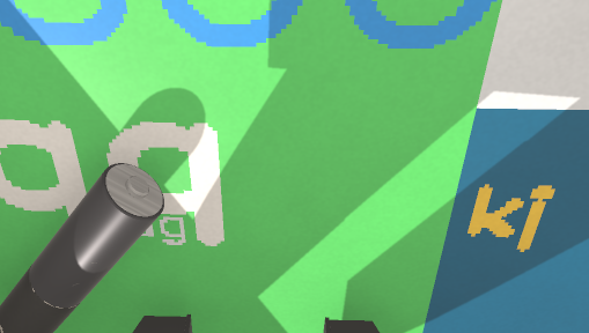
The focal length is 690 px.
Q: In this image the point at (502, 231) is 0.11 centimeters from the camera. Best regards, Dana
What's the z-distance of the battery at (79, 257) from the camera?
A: about 10.3 centimeters
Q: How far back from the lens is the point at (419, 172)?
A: about 10.5 centimeters
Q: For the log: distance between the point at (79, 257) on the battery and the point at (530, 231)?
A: about 7.1 centimeters
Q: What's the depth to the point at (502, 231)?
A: About 11.3 centimeters, going by the photo. Is 0.11 centimeters a typo?
